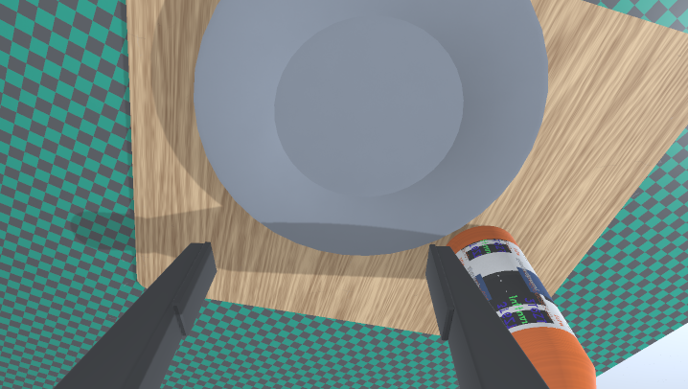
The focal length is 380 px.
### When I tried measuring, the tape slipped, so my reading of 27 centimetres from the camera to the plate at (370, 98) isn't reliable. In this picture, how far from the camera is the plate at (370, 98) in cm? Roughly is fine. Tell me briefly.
Roughly 22 centimetres from the viewpoint.

